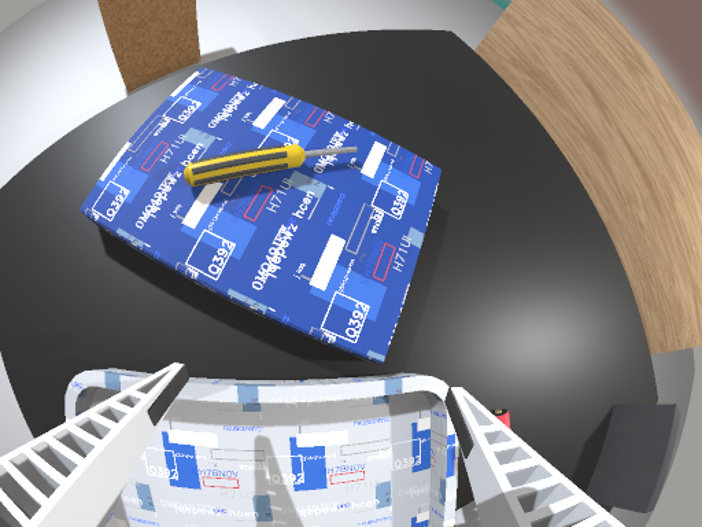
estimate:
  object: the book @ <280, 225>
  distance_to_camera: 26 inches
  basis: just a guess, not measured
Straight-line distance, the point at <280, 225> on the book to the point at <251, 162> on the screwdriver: 1.4 inches.
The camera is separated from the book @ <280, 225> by 5.4 inches.
